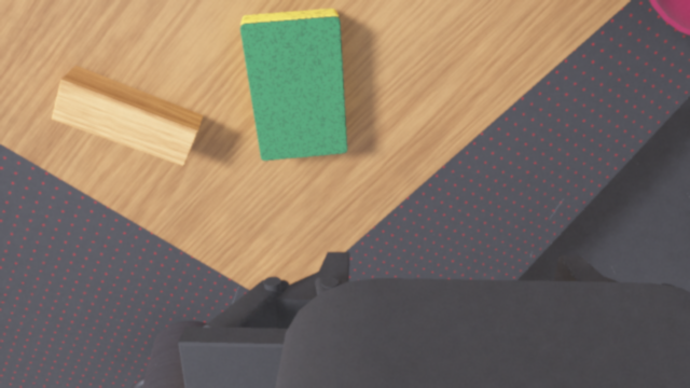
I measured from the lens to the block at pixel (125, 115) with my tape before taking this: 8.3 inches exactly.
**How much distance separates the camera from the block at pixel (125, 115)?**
8.3 inches.

